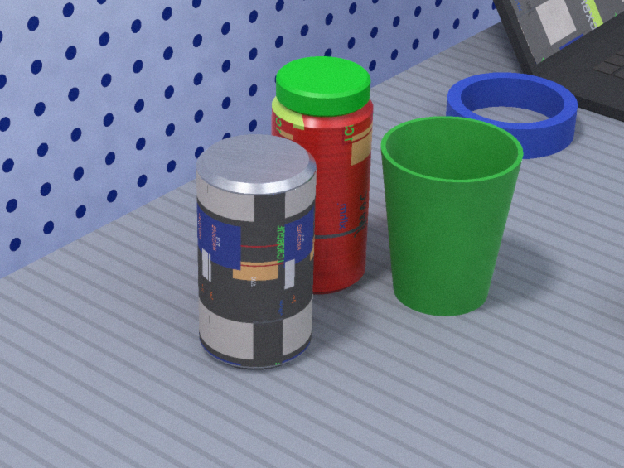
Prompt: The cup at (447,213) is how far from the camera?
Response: About 91.1 centimetres.

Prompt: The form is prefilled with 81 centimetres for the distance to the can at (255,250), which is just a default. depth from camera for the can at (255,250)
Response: About 86 centimetres.

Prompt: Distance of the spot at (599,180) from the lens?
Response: About 111.3 centimetres.

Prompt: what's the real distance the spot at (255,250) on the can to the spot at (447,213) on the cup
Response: About 12.2 centimetres.

